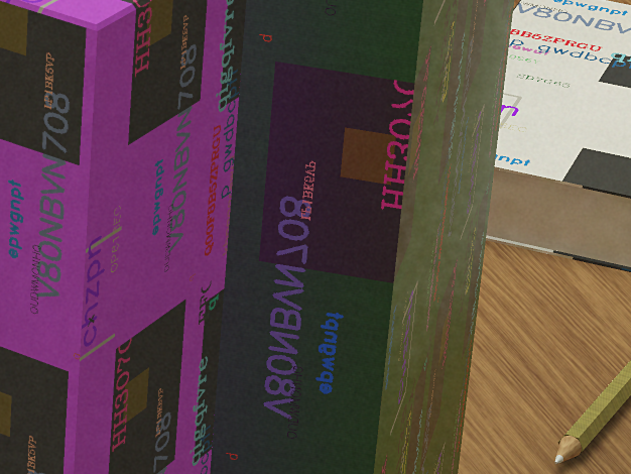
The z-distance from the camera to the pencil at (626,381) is 41 inches.
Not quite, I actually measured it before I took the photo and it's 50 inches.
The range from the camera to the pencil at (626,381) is 50 inches.
